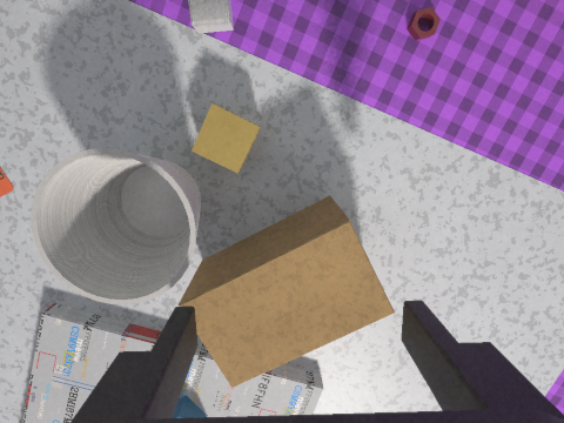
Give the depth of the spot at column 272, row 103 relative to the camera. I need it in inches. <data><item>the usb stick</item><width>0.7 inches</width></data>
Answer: Roughly 9.4 inches.
